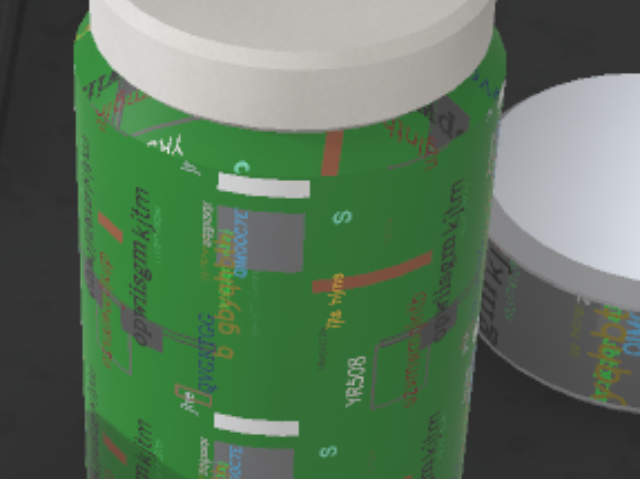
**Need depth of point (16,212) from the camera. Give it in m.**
0.537

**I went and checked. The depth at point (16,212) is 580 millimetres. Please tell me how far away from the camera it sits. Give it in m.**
0.58

